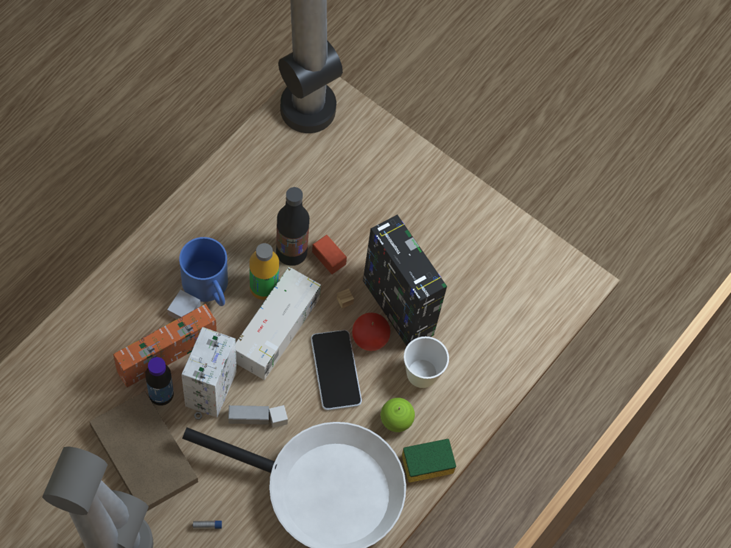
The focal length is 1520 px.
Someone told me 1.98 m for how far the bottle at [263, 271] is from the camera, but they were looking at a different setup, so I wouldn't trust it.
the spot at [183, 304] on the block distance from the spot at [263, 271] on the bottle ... 0.18 m
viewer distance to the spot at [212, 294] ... 2.83 m
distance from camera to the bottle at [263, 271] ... 2.75 m
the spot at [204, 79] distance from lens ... 3.89 m
